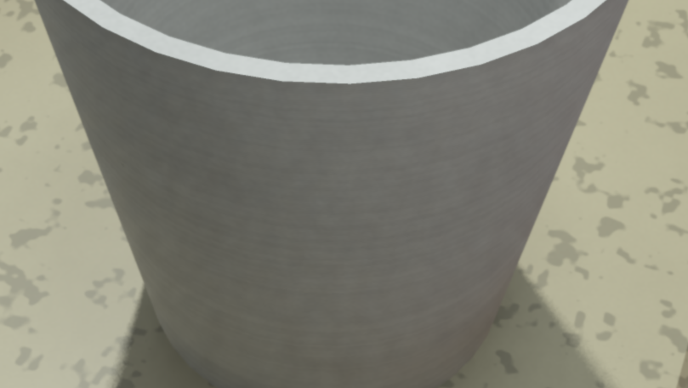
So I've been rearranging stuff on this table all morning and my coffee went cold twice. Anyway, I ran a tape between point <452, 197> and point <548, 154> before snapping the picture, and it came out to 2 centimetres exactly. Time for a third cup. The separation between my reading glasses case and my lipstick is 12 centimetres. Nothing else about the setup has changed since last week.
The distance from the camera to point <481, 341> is 28 centimetres.
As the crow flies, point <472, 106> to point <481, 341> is 9 centimetres.
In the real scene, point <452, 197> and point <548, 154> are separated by 2 centimetres, point to point.
